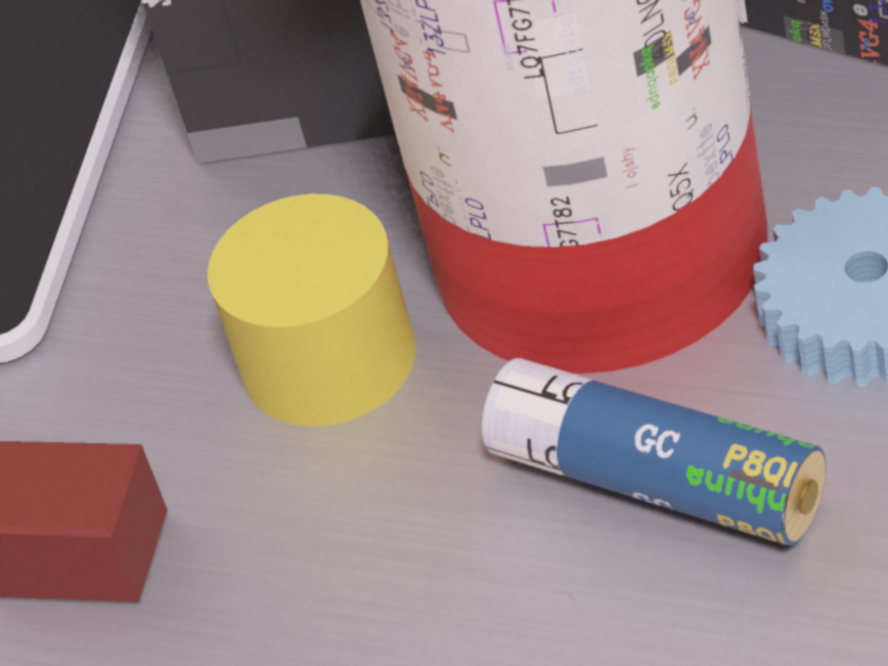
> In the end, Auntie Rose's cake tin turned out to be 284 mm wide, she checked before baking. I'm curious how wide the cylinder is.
Approximately 39 mm
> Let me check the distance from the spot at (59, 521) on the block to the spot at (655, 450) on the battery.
Approximately 123 mm
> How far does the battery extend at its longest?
Approximately 73 mm
